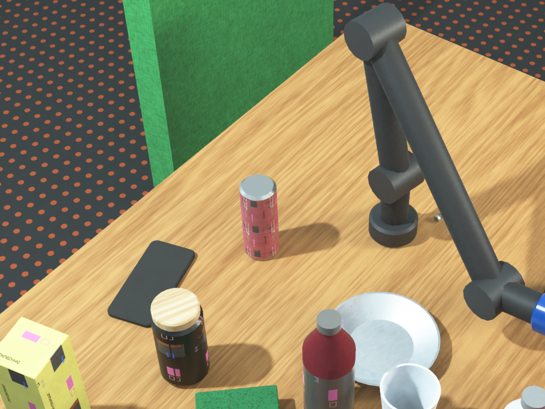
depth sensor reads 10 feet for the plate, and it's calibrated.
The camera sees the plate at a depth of 10 feet.
